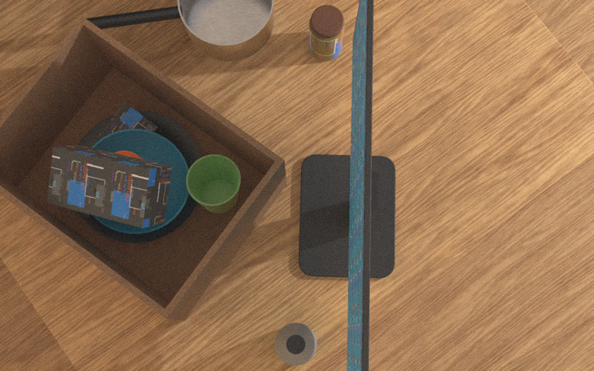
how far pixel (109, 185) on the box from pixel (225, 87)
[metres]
0.37 metres
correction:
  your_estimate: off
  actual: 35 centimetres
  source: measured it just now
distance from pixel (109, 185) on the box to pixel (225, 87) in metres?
0.35 metres
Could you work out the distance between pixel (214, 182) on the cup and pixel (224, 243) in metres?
0.19 metres
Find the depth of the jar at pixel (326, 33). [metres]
1.36 metres
